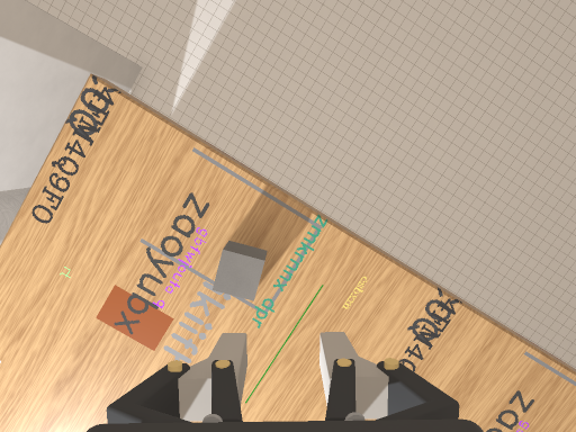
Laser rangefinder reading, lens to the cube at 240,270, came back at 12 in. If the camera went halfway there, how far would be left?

6 in

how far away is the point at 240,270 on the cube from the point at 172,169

Approximately 3.7 in

